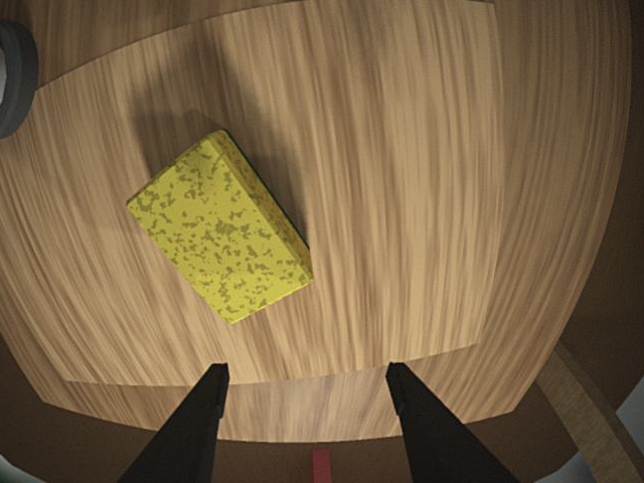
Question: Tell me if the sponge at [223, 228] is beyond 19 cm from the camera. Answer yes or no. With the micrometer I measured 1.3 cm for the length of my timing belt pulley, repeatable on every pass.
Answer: no

